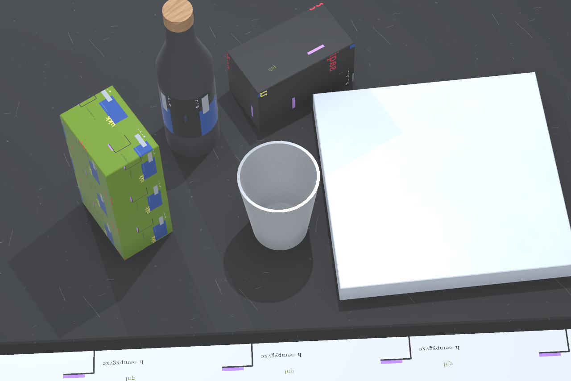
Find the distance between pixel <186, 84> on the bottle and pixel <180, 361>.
1 meter.
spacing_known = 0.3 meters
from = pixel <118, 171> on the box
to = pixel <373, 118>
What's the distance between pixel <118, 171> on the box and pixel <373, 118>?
0.3 meters.
